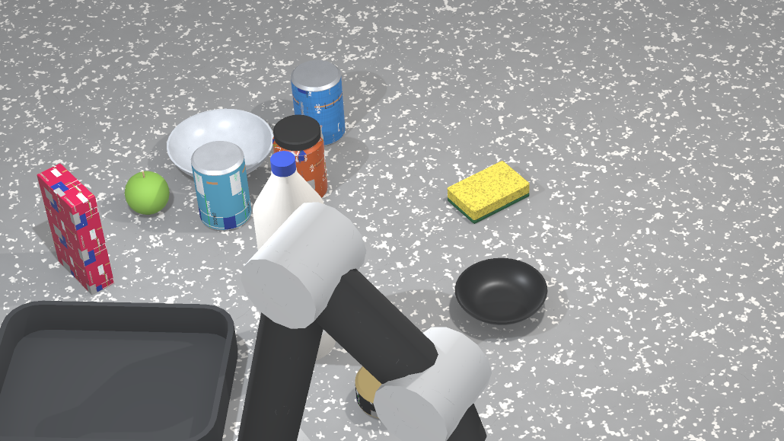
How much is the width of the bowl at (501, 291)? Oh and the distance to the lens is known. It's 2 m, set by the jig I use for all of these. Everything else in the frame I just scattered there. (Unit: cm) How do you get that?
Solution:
Depth ≈ 200.0 cm (from the question)
Edge pixels: (455, 291), (546, 291)
Span in pixels = 546 − 455 = 91 px
Focal length ≈ 1680 px
Actual span = depth × span in pixels ÷ focal length = 200.0 × 91 ÷ 1680 = 10.8 cm
